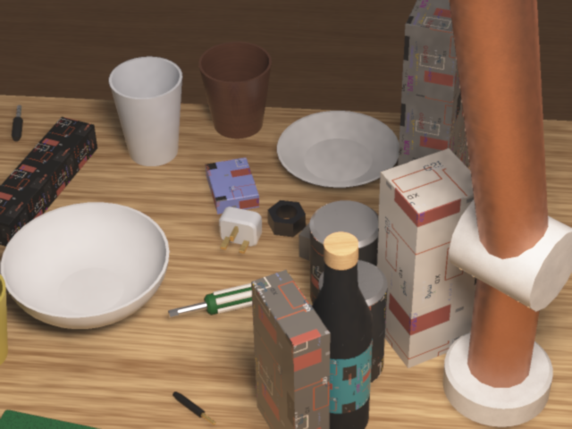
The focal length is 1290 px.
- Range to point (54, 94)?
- 119.7 inches.
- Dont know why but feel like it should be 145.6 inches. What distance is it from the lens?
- 119.7 inches.
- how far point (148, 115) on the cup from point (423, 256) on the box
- 17.2 inches.
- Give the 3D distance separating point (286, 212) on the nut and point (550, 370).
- 14.7 inches.
